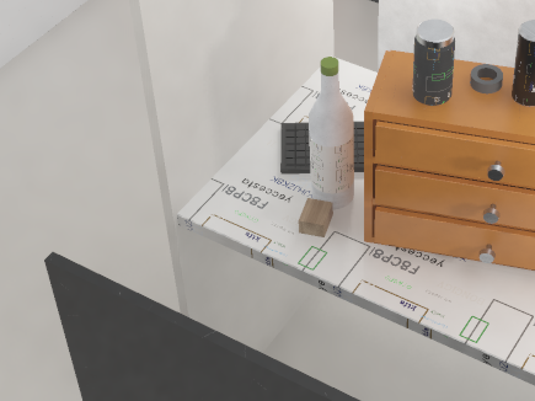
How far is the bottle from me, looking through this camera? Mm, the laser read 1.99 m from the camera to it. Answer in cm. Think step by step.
Depth = 199.0 cm, as given
So the depth is 199.0 cm.
